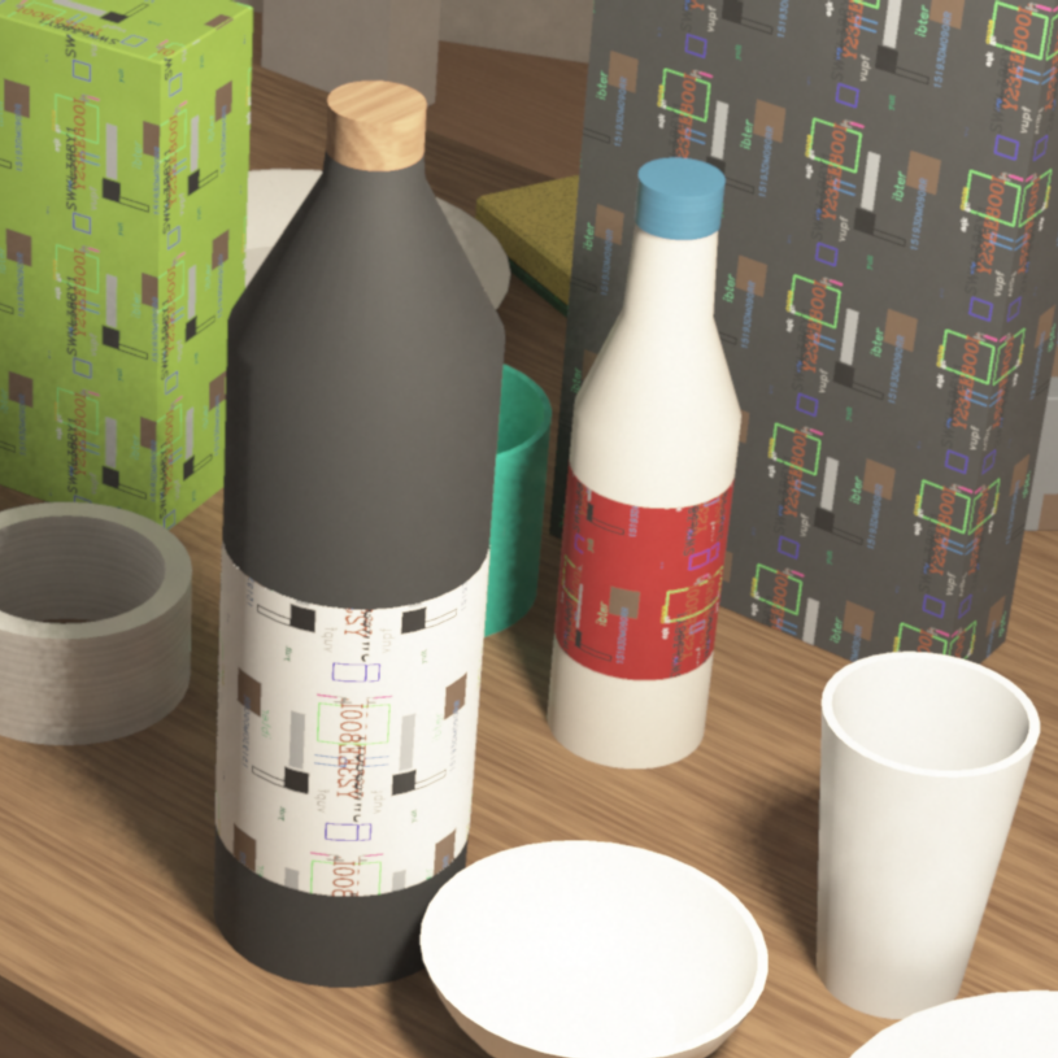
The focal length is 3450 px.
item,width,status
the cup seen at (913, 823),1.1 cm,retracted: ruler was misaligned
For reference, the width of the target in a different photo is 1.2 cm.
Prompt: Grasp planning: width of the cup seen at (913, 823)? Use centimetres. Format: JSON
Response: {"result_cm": 6.1}

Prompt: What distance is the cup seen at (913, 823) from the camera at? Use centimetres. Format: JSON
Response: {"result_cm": 112.1}

